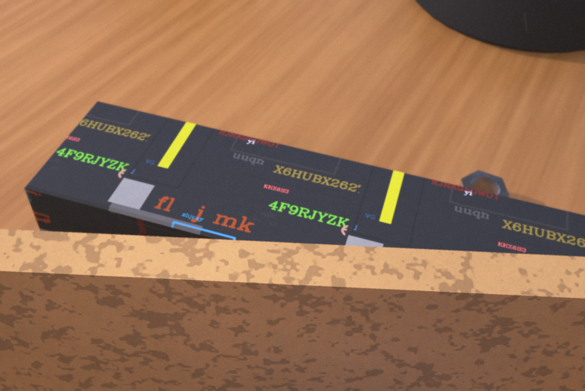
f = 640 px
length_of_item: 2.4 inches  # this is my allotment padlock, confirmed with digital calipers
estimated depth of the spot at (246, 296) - 5 inches
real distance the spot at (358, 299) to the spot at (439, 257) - 0.7 inches
